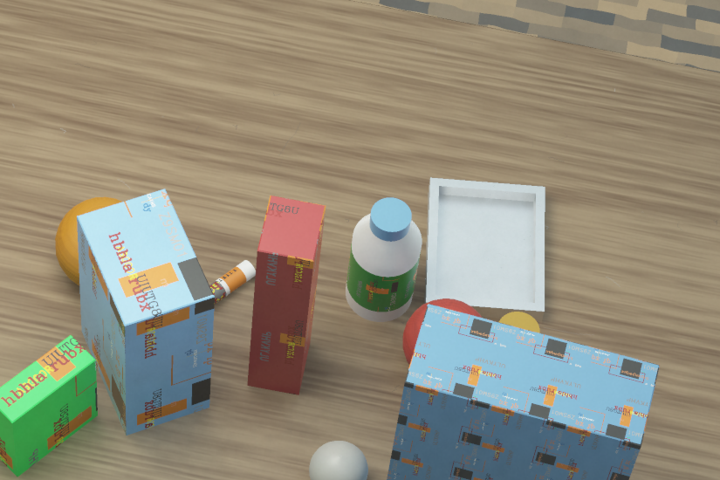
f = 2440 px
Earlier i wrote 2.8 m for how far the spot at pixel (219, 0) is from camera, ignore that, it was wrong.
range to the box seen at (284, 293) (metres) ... 1.7
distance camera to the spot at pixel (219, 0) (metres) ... 2
